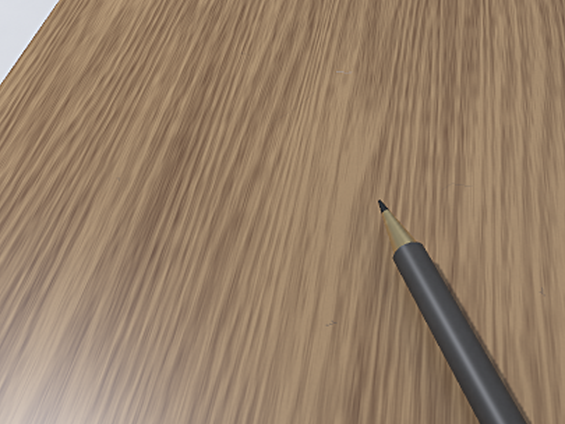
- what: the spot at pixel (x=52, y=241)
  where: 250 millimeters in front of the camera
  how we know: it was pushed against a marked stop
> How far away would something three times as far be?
That comes to 750 millimeters.
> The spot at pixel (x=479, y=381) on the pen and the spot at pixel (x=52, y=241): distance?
Straight line: 153 millimeters.
